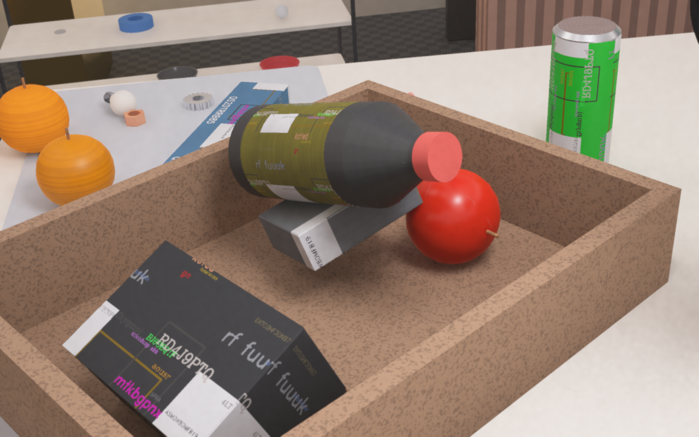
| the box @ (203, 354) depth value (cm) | 49.5 |
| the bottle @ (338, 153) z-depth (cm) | 58.2 |
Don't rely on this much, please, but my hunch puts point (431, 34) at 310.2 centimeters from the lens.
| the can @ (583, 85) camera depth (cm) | 74 |
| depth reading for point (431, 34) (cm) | 311.7 |
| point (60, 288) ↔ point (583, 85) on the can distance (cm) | 42.3 |
